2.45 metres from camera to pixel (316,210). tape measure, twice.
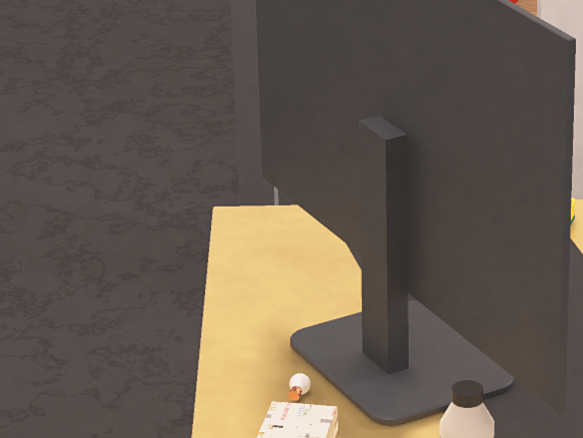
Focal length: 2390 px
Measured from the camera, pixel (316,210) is 2.45 metres away.
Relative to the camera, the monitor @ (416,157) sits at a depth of 2.23 metres.
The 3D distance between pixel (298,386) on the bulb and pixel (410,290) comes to 0.14 metres.
